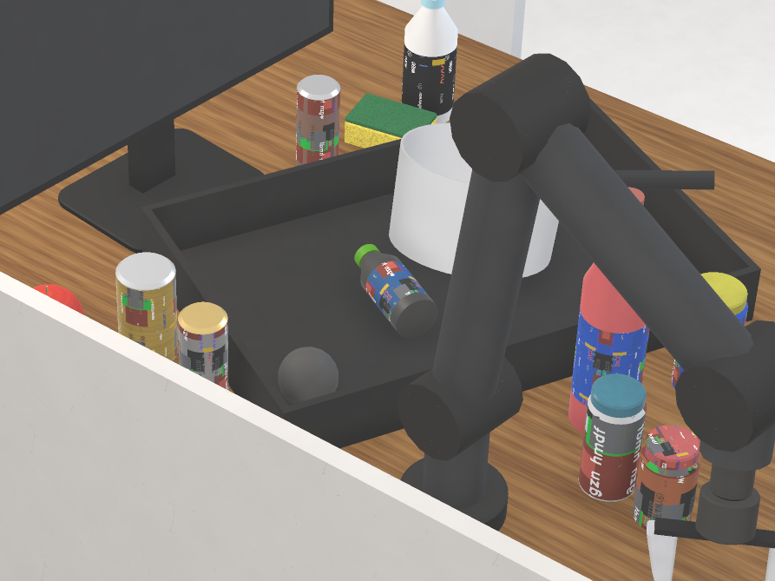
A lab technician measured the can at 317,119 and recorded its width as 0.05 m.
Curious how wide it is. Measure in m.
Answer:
0.05 m
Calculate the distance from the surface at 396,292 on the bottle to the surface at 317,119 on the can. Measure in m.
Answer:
0.29 m
